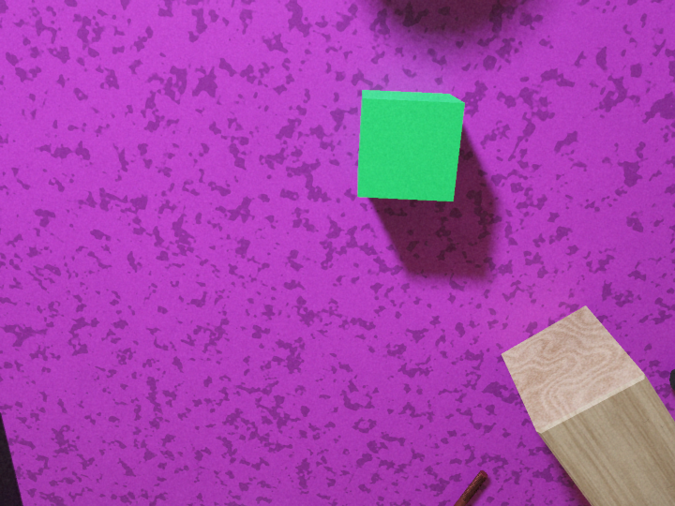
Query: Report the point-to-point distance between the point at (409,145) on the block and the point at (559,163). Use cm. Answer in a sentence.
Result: Measured point to point, the point at (409,145) on the block and the point at (559,163) are 7.9 cm apart.
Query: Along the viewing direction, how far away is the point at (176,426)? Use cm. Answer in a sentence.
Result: In camera coordinates, the point at (176,426) has a depth of 30.1 cm.
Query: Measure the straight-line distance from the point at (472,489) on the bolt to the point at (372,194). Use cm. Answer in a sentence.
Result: A straight line from the point at (472,489) on the bolt to the point at (372,194) would be 18.4 cm long.
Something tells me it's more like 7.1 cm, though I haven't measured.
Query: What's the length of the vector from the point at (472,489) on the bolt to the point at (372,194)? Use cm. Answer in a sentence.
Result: The vector from the point at (472,489) on the bolt to the point at (372,194) has a length of 18.4 cm.
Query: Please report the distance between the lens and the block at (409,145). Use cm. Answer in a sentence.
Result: The block at (409,145) has a depth from the camera of 20.7 cm.
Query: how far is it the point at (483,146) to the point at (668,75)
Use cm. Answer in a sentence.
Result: The distance from the point at (483,146) to the point at (668,75) is 7.9 cm.
